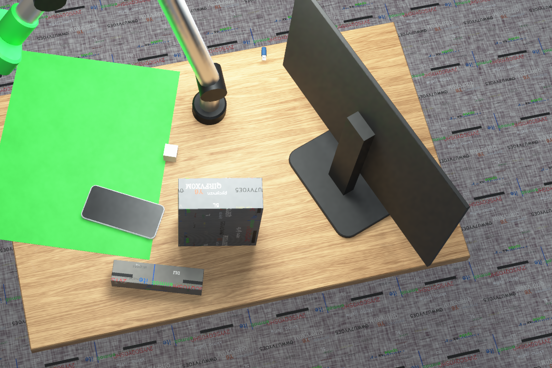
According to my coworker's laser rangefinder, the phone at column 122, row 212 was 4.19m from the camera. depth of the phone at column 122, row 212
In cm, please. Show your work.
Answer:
Depth = 419.0 cm (given)
So the depth is 419.0 cm.
